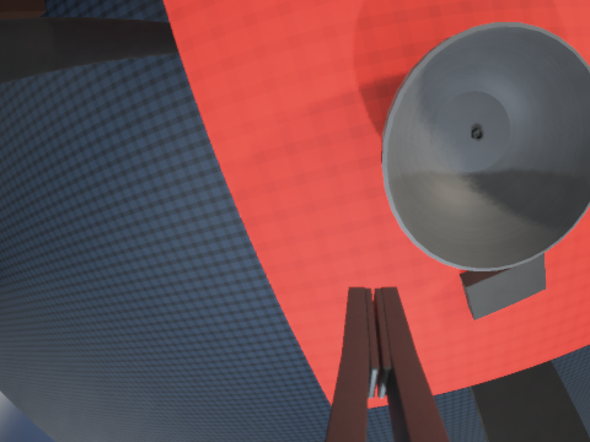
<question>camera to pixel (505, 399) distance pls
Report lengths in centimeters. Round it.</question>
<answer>136 centimetres</answer>
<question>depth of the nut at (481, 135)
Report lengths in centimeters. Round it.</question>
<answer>25 centimetres</answer>
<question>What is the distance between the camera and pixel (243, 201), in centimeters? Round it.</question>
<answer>31 centimetres</answer>
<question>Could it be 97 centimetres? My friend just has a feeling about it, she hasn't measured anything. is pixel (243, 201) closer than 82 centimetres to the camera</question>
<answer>yes</answer>
